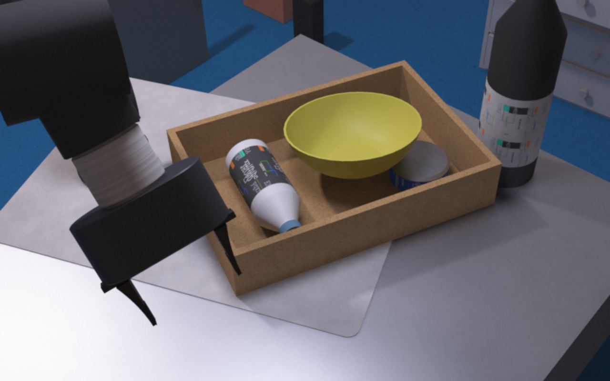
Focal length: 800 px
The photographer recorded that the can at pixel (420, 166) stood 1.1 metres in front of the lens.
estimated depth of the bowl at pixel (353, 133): 1.17 metres
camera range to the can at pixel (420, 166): 1.1 metres
